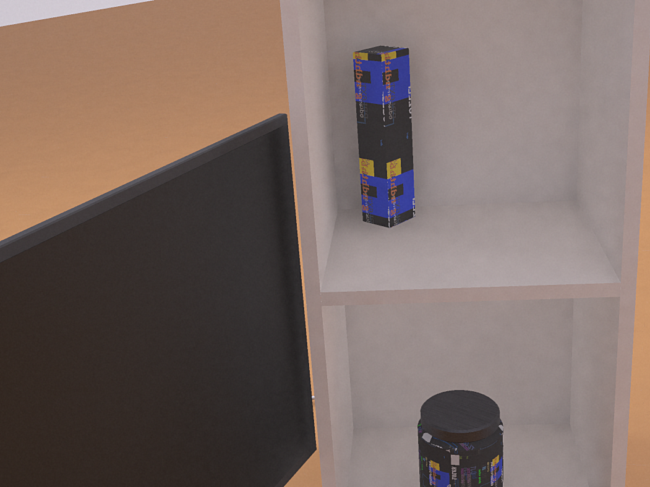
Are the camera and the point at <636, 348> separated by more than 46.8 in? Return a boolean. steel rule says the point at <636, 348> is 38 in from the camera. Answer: false
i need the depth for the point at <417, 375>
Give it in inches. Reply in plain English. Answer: Relative to the camera, the point at <417, 375> sits at a depth of 32.3 in.
